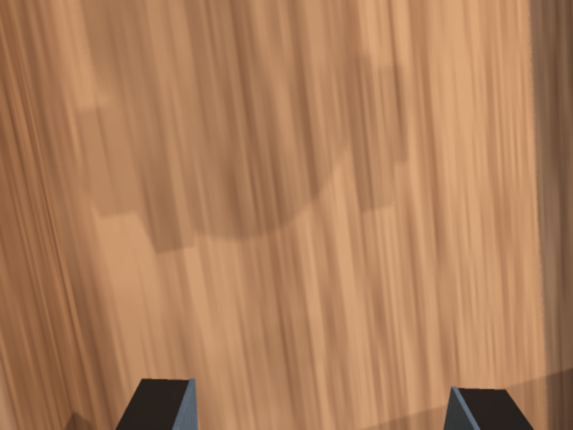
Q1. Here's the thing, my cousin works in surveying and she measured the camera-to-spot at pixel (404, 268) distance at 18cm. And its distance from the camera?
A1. 18cm

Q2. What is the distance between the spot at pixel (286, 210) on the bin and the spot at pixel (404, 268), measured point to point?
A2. 6.2cm

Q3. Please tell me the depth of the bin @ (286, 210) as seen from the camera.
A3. 16.5cm

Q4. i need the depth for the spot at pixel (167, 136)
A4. 15.1cm

